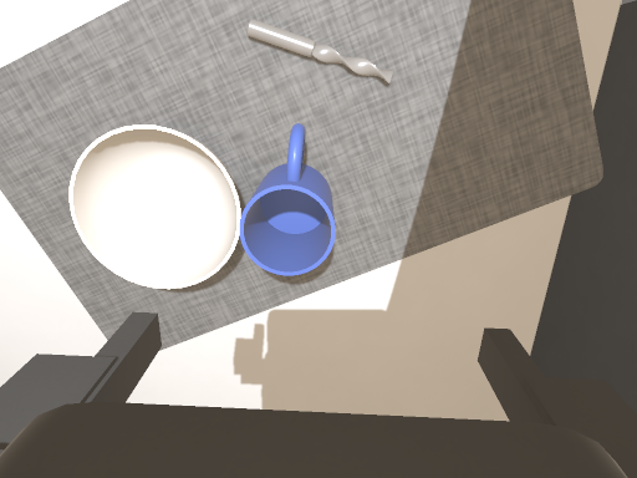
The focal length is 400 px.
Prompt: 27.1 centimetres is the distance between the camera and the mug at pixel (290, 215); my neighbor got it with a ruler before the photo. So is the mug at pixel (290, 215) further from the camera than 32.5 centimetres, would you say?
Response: Nope

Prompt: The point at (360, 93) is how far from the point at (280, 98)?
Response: 4.9 centimetres

